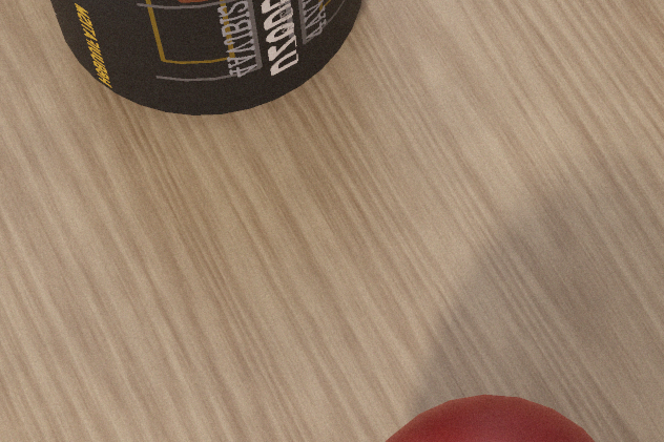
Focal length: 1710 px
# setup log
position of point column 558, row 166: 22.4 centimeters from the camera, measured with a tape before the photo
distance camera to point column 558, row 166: 22.4 centimeters.
